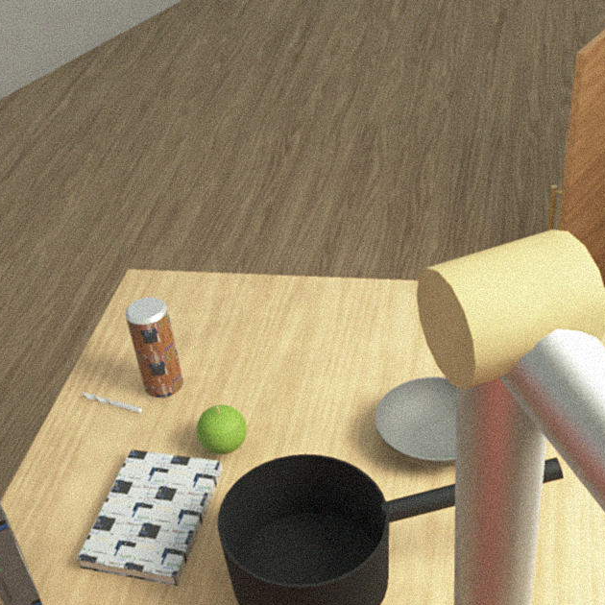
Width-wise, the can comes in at 0.05 meters.
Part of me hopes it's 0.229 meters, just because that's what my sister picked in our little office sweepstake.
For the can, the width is 0.05 meters.
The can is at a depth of 1.199 meters.
